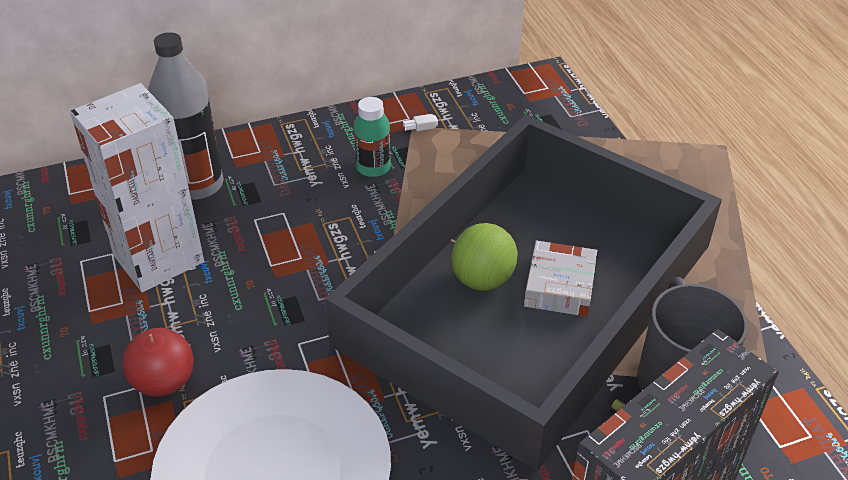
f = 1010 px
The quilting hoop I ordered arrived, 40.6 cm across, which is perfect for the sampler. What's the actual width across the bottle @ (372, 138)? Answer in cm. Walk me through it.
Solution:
Depth ≈ 123.7 cm
Opposite edges: (354, 137), (389, 137)
Span in pixels = 389 - 354 = 35 px
True span = depth · span in pixels / focal length = 123.7 · 35 / 1010 = 4.3 cm
